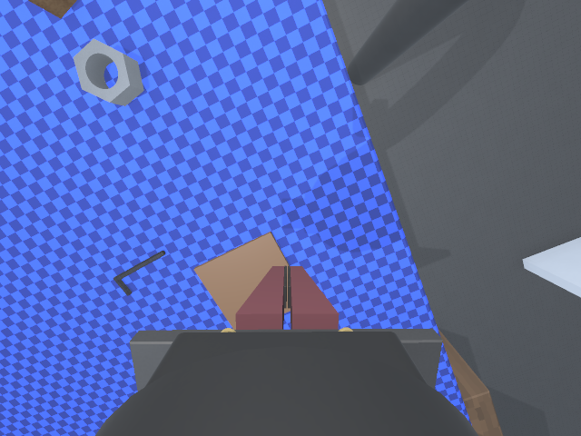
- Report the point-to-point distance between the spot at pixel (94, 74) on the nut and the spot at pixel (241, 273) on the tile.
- 17.7 centimeters.
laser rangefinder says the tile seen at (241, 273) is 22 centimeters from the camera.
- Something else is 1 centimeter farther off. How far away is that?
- 23 centimeters.
